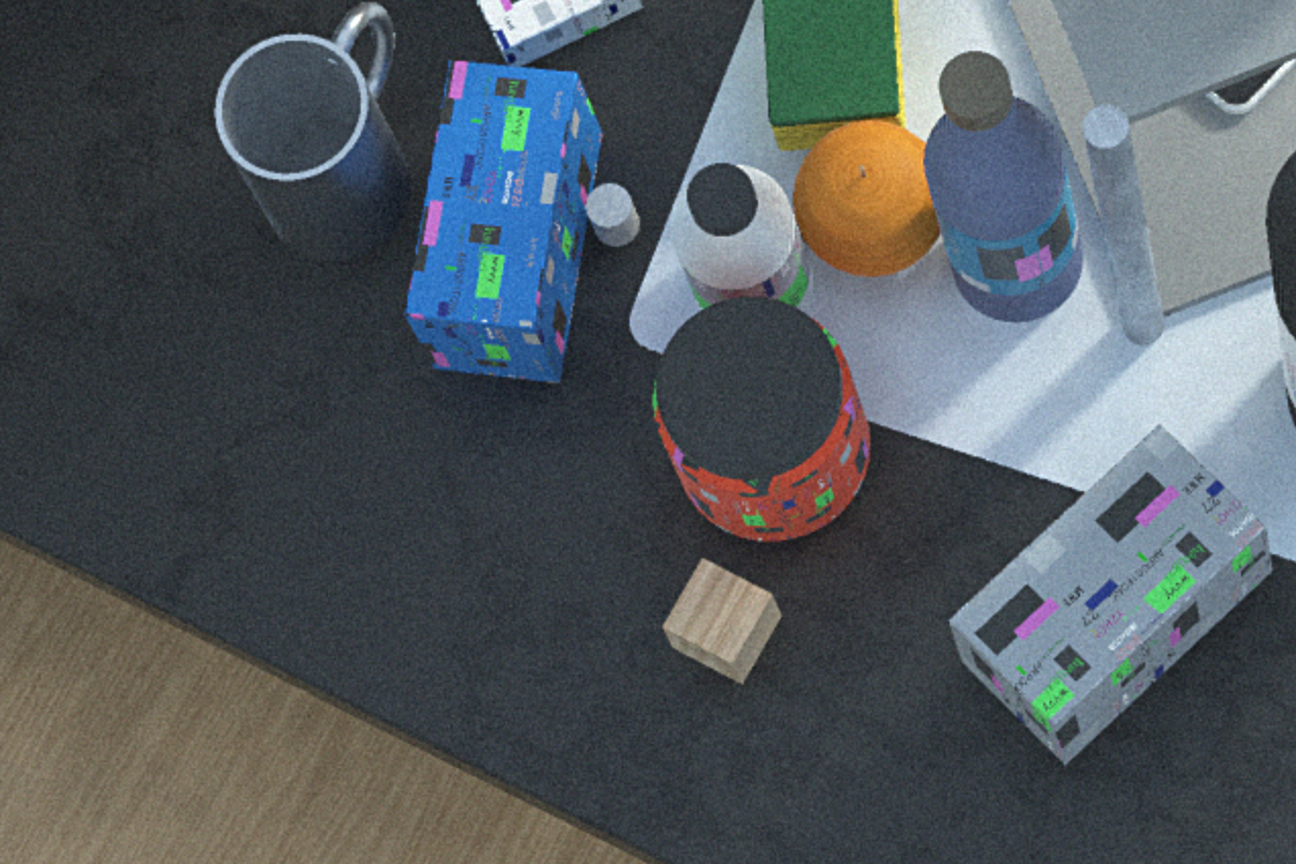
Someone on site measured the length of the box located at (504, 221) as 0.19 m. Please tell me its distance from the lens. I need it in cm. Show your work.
Actual size = 19.0 cm (as stated)
Opposite edges: (478, 371), (530, 68)
Apparent size = sqrt((530 - 478)^2 + (371 - 68)^2) = 307 px
Focal length: about 6080 px
Depth = focal length * actual size / apparent size = 6080 * 19.0 / 307 = 376.3 cm
